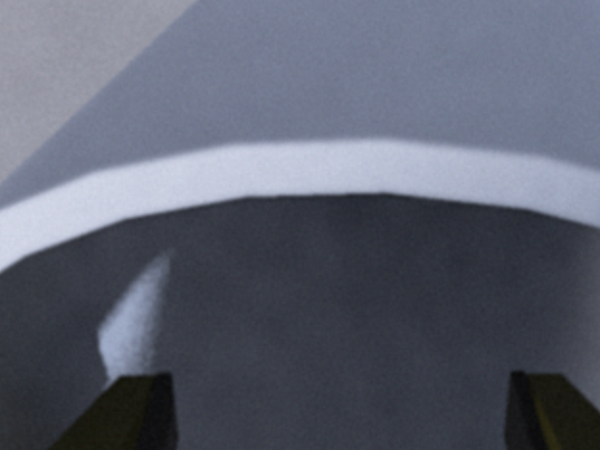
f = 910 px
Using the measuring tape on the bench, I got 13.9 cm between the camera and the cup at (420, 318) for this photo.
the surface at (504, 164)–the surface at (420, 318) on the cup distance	9.8 cm.
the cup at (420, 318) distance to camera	13.9 cm.
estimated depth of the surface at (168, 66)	6.3 cm.
